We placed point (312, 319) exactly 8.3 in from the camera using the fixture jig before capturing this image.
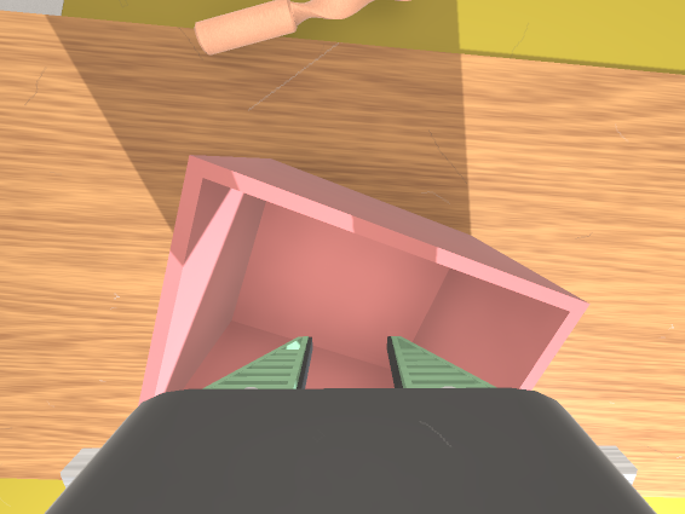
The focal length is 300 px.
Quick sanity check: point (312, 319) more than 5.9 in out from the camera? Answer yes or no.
yes
